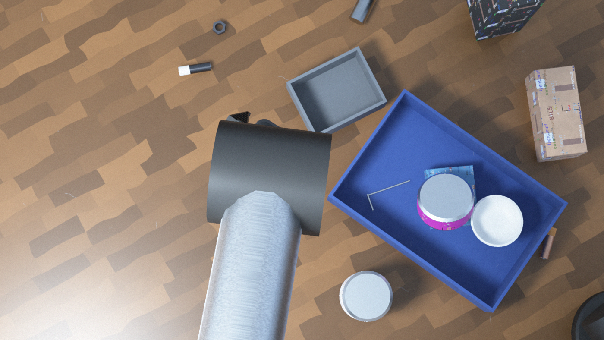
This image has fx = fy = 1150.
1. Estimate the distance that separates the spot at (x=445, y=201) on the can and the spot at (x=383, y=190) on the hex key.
approx. 0.12 m
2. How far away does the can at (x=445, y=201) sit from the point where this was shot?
approx. 1.71 m
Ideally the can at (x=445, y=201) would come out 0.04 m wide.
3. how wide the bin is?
approx. 0.13 m
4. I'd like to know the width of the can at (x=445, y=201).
approx. 0.08 m
